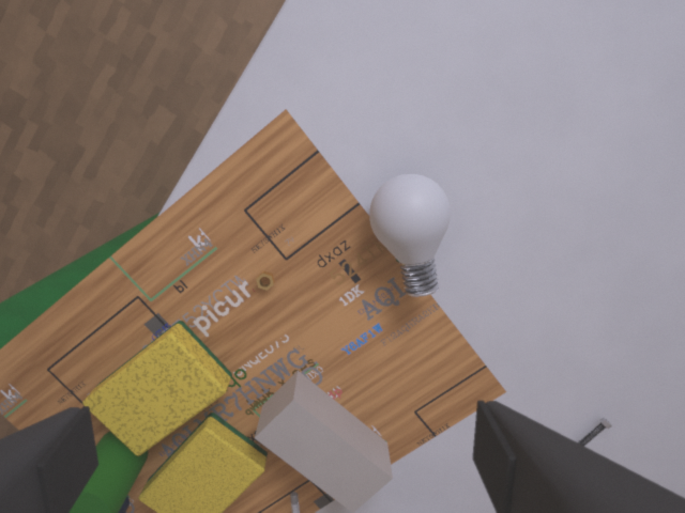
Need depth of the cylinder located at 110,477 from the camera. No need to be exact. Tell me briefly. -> Estimated at 15 in.
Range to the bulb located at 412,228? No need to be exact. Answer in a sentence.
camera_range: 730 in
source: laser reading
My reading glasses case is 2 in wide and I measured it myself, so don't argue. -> 730 in can't be right. It looks like about 13 in.
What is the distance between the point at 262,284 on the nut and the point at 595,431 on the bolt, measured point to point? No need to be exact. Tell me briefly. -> roughly 12 in
